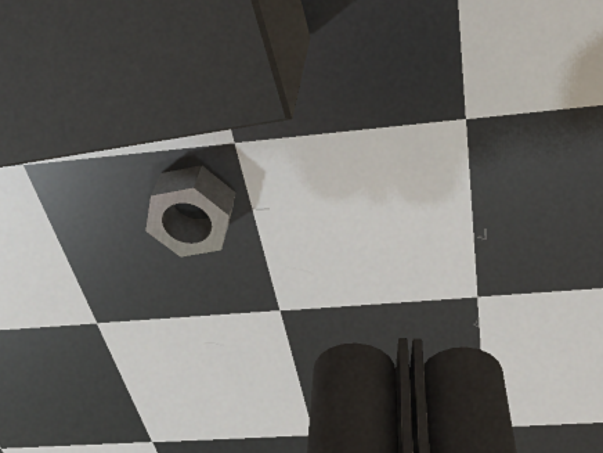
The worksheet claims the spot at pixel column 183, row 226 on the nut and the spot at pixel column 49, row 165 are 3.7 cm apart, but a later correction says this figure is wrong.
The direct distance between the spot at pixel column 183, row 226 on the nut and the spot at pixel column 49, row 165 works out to 3 cm.
